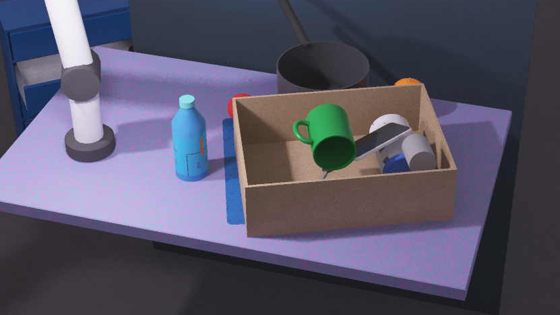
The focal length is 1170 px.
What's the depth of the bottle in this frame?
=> approx. 2.31 m
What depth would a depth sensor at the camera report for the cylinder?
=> approx. 2.21 m
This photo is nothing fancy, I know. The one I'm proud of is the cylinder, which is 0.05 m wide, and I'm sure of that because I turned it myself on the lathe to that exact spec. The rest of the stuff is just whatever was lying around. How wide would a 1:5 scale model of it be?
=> 0.01 m
